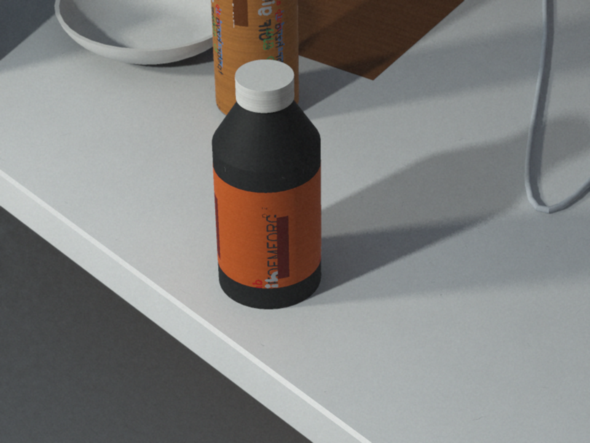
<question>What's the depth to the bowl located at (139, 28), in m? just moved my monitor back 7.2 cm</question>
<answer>~1.131 meters.</answer>
